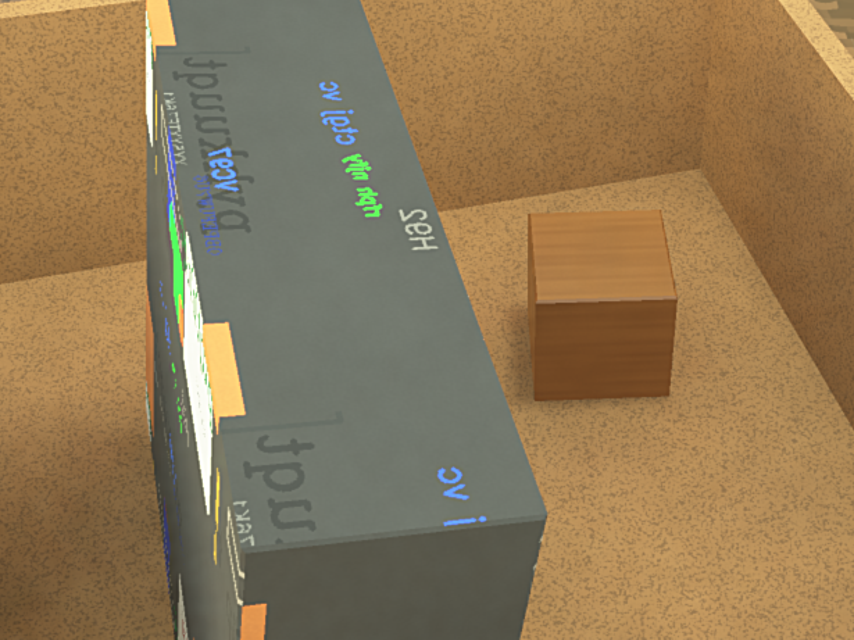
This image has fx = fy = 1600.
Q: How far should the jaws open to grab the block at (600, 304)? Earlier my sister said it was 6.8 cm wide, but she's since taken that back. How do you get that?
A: Depth: about 54.7 cm
Edges: (528, 307), (676, 303)
Span in pixels = sqrt((676 - 528)^2 + (307 - 303)^2) = 148 px
Physical span = depth * span in pixels / focal length = 54.7 * 148 / 1600 = 5.1 cm
